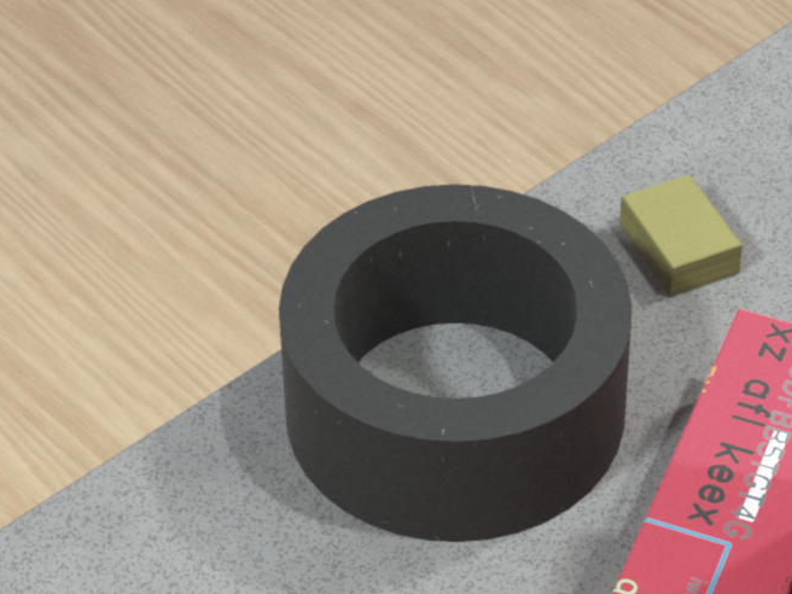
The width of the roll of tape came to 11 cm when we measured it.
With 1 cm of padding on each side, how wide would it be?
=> 13 cm
